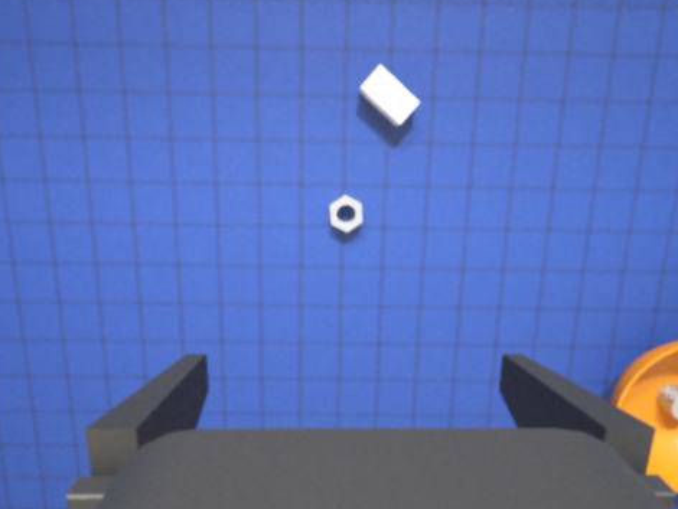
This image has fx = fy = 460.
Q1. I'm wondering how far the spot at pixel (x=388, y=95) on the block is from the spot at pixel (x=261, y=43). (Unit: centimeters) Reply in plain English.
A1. Somewhere around 11.1 centimeters.

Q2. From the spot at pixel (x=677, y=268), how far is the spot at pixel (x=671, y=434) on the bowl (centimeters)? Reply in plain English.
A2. I'd say 16.1 centimeters.

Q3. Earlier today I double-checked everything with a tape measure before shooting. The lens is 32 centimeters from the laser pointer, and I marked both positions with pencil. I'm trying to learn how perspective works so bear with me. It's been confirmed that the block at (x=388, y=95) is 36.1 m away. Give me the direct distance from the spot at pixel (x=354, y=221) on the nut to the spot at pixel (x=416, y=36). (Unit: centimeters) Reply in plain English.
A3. My estimate is 15.5 centimeters.

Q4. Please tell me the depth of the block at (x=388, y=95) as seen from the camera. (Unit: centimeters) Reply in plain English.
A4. It looks closer to 36.1 centimeters, so I'd double-check that 36.1 m.

